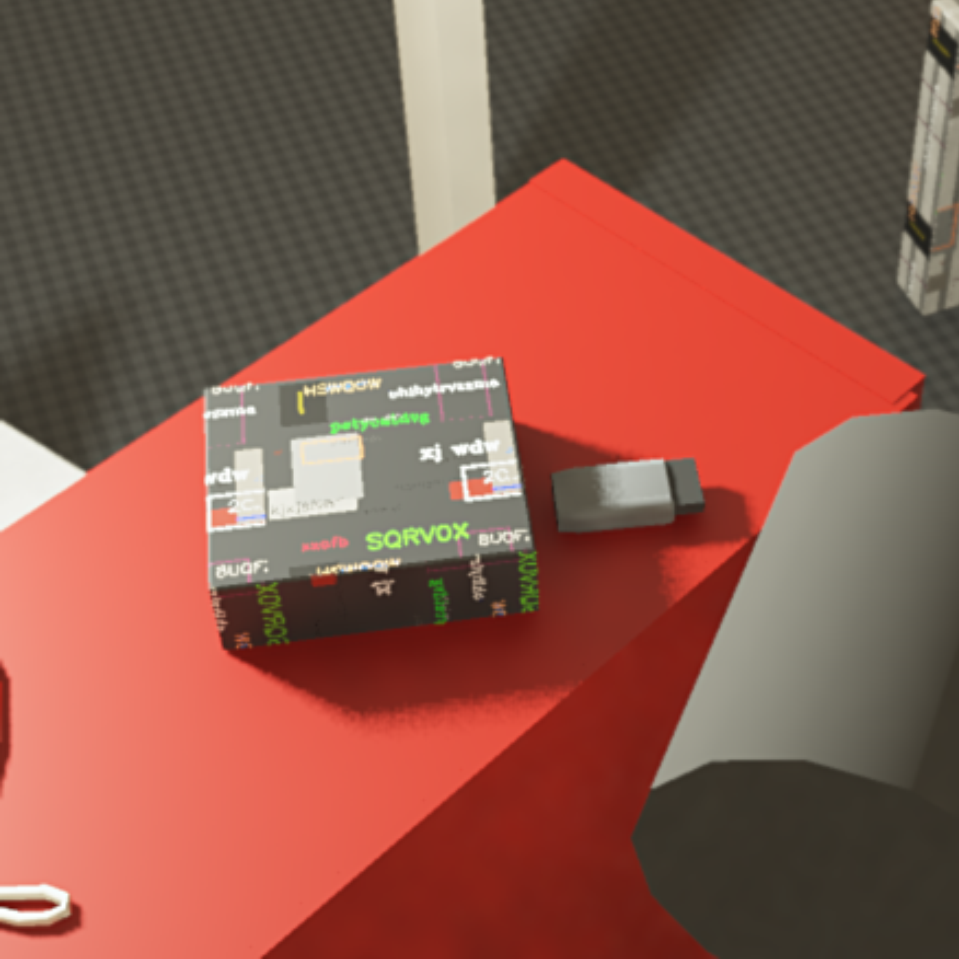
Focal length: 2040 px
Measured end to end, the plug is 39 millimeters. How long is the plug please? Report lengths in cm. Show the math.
Actual size ~ 3.9 cm (given)
There's nothing to calculate: the length is 3.9 cm.
